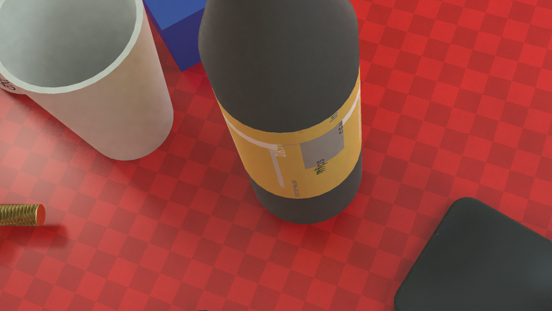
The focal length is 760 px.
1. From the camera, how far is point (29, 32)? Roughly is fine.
14 inches
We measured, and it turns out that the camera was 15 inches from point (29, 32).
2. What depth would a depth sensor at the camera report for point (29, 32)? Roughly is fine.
15 inches
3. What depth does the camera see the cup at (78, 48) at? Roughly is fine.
16 inches
